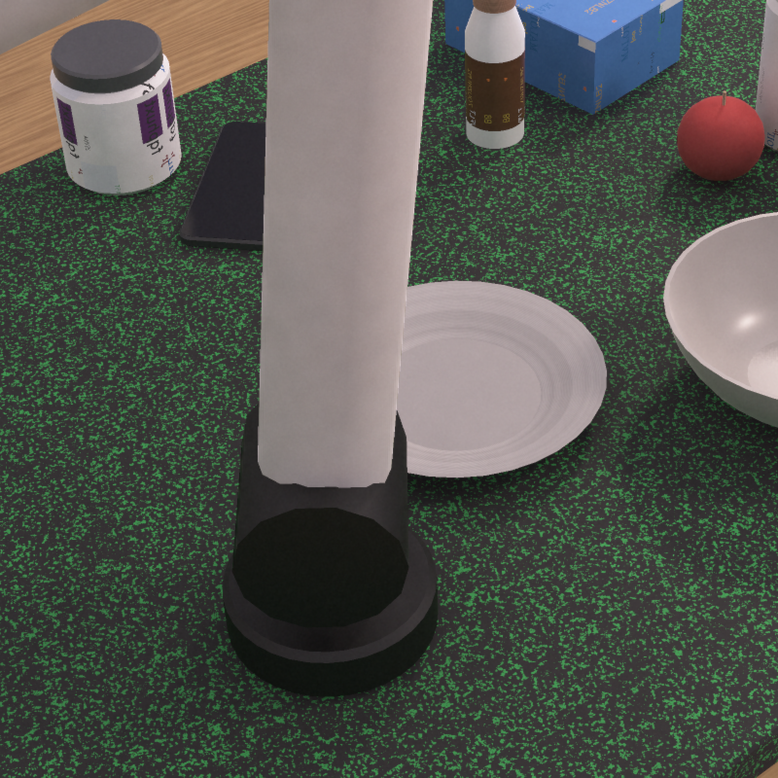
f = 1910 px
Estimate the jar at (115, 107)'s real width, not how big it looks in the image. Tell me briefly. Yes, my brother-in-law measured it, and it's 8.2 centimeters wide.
8.2 centimeters wide.
